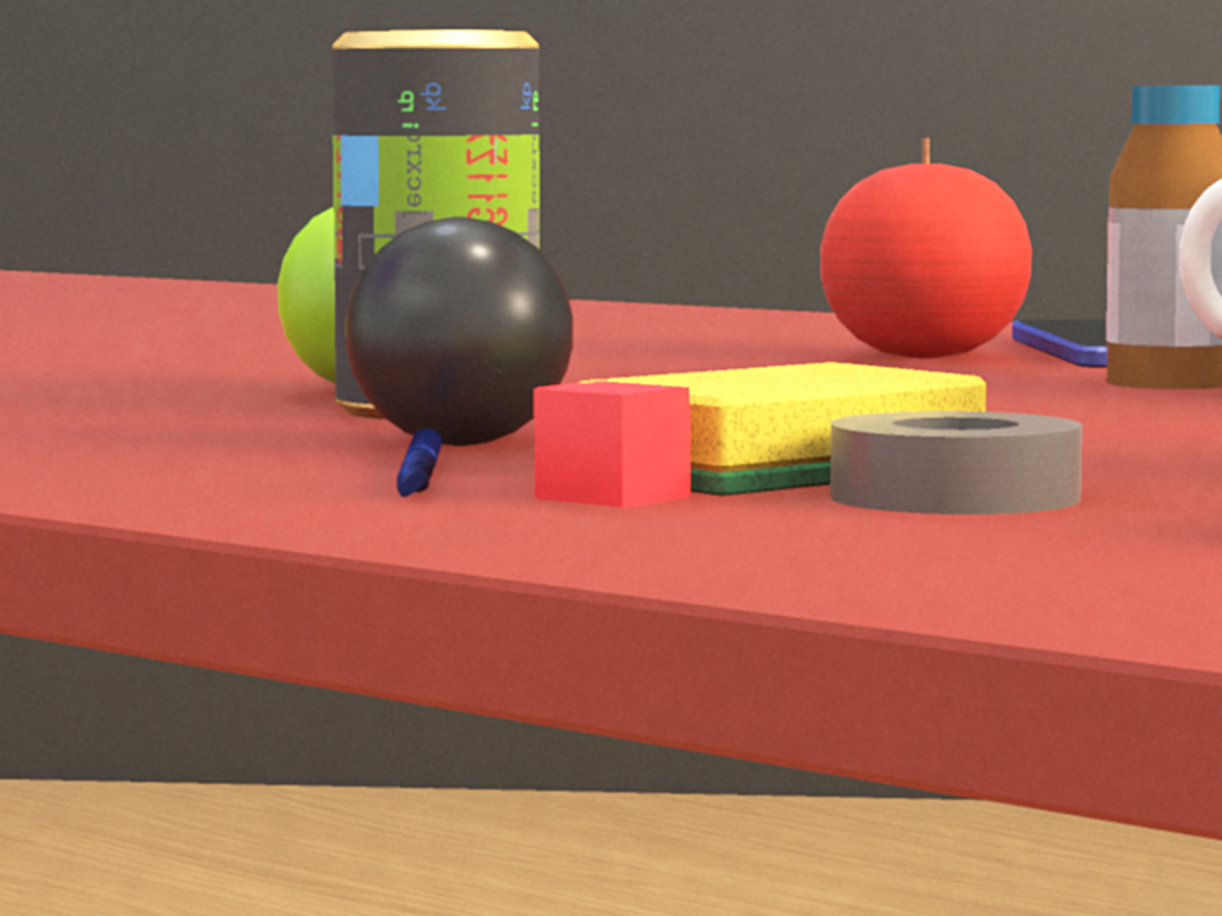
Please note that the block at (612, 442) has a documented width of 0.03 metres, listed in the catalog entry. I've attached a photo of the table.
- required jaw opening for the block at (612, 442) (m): 0.03
